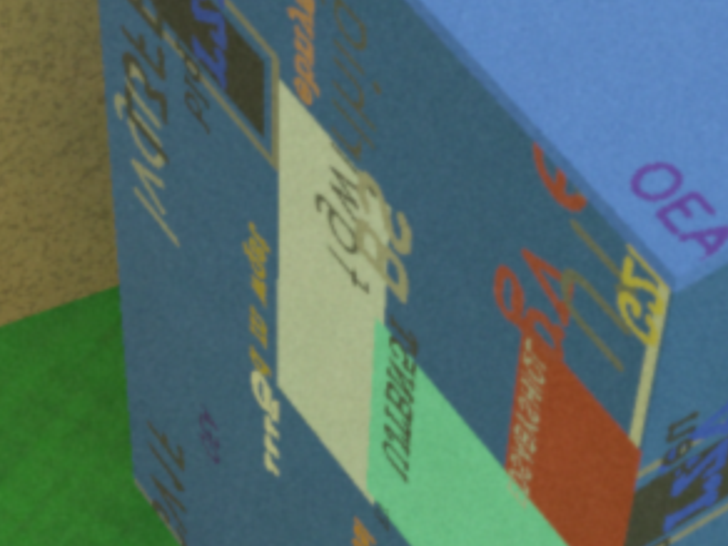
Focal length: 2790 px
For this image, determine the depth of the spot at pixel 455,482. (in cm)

30.9 cm.

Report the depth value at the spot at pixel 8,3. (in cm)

38.5 cm.

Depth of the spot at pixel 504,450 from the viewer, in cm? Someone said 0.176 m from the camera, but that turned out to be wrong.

29.2 cm.

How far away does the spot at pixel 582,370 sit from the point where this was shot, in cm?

26.6 cm.

